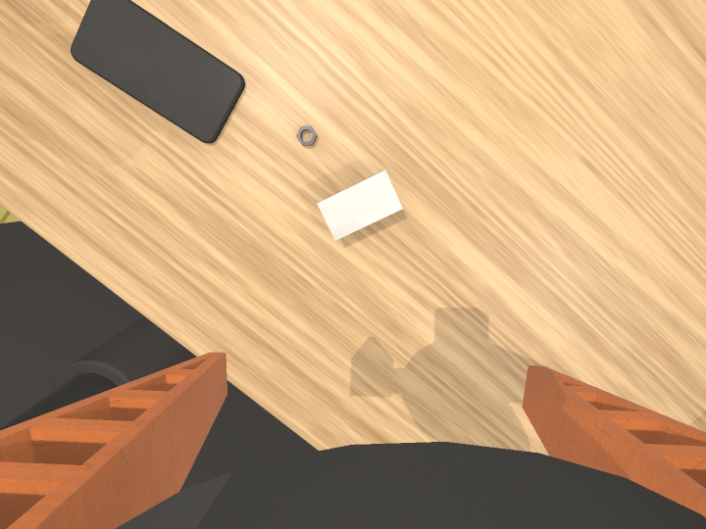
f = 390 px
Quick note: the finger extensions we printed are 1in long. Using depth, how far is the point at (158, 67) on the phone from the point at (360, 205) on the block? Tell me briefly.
Approximately 8.4in.
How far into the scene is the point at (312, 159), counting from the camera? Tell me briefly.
14.2in, roughly.
